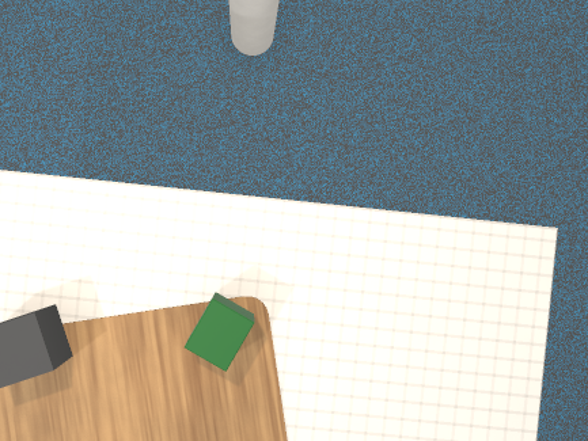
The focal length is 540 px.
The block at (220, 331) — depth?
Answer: 36.3 centimetres
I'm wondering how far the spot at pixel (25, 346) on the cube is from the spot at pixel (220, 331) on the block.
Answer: 13.1 centimetres
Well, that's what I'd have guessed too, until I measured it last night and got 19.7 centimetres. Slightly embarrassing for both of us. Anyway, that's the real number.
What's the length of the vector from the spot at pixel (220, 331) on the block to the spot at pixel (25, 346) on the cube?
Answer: 19.7 centimetres
